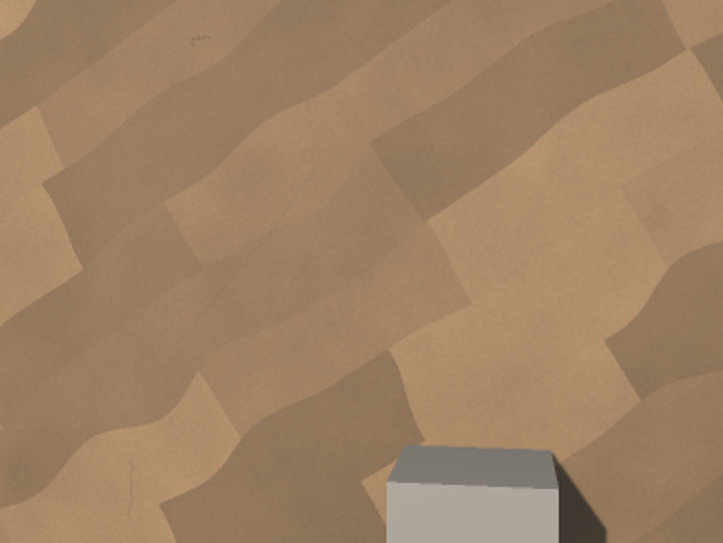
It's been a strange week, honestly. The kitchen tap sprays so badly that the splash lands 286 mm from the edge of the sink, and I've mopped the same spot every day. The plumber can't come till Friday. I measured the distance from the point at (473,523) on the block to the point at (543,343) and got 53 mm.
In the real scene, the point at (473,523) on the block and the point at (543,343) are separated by 53 mm, point to point.
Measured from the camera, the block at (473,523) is 199 mm away.
